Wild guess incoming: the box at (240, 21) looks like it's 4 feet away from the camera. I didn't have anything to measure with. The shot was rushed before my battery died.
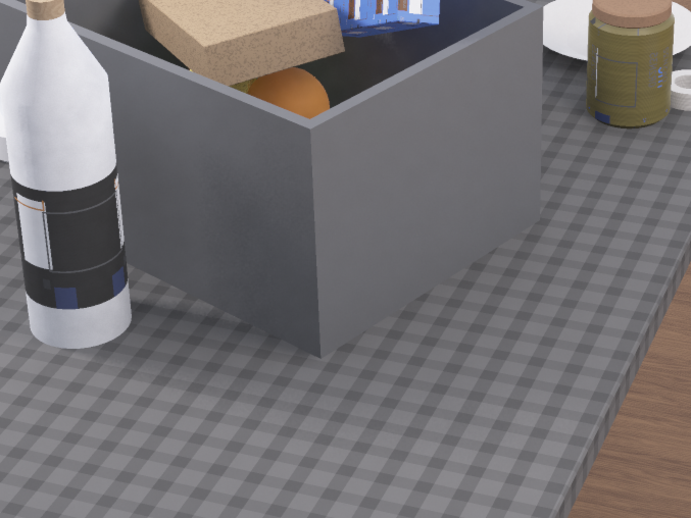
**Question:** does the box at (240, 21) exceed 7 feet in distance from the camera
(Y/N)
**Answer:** N

